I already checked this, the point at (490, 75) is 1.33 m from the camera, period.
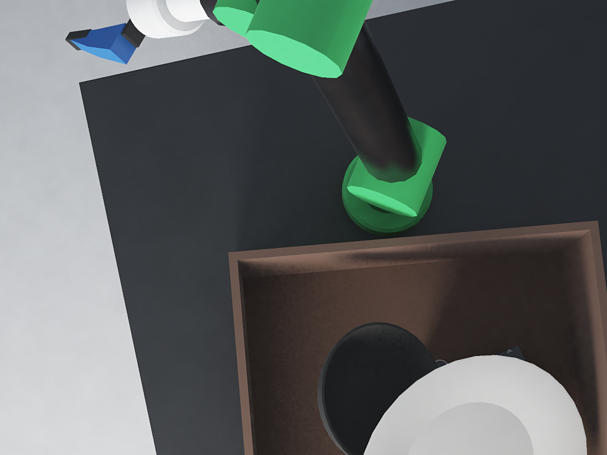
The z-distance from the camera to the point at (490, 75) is 1.33 m.
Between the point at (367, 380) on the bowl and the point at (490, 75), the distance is 0.33 m.
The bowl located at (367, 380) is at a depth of 1.2 m.
